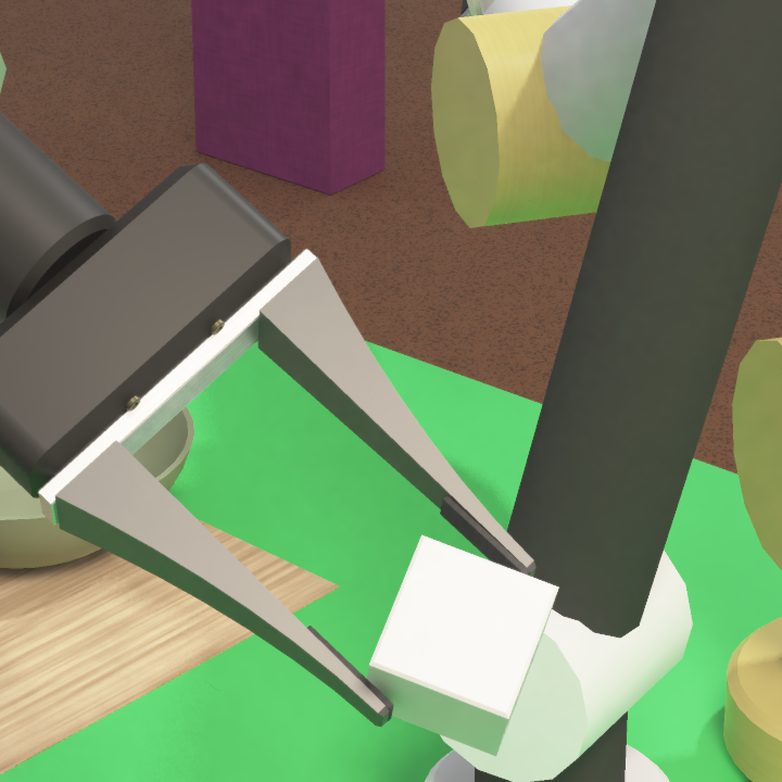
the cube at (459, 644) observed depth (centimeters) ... 81.1
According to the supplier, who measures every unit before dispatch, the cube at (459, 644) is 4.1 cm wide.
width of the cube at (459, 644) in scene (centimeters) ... 4.1
